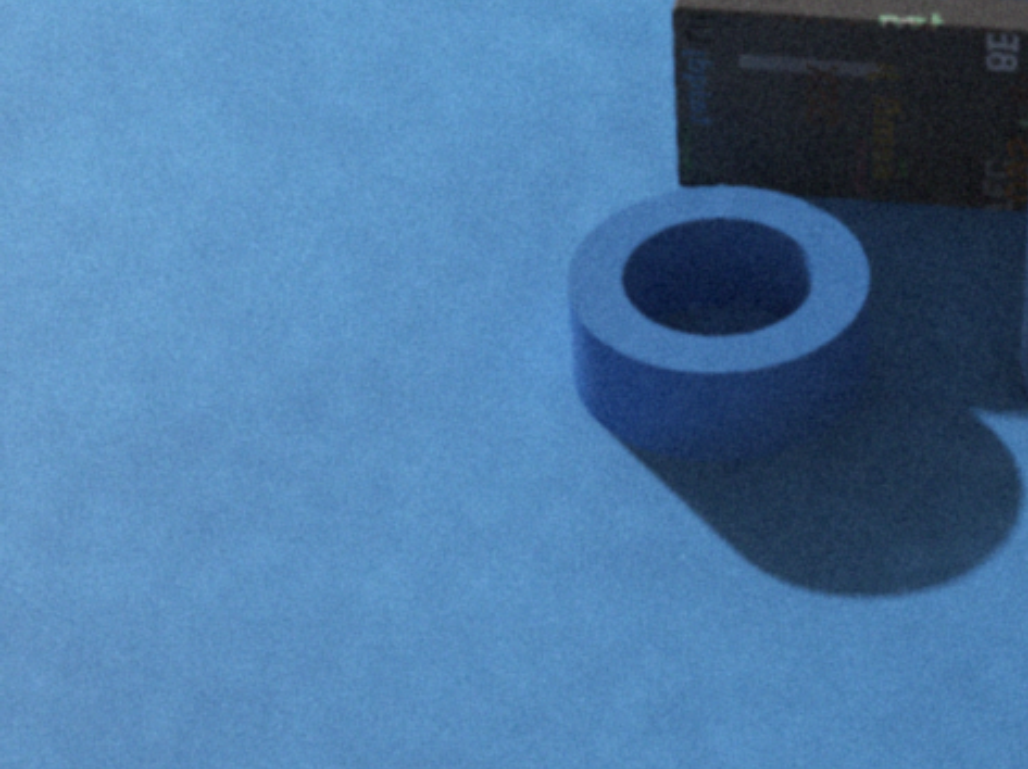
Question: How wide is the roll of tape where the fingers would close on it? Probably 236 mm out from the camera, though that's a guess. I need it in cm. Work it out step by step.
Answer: Distance from the camera ≈ 47.7 cm
Edge pixels: (570, 324), (868, 324)
Span in the image = 868 − 570 = 298 px
Focal length ≈ 2930 px
Actual span = distance from the camera × span in the image / focal length = 47.7 × 298 / 2930 = 4.9 cm
